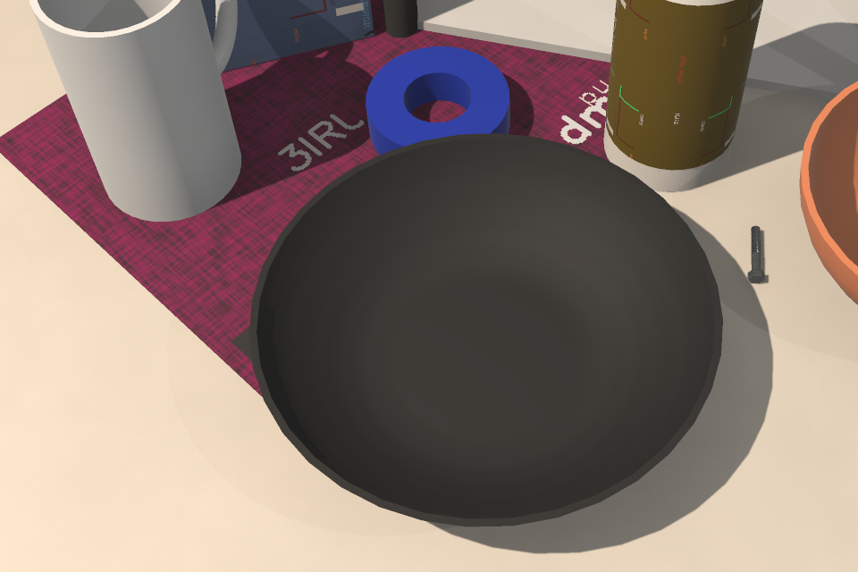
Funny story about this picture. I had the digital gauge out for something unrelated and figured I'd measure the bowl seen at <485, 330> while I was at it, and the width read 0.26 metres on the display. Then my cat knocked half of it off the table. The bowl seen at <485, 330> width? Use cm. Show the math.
Real span = 26.0 cm (as stated)
There's nothing to calculate: the width is 26.0 cm.
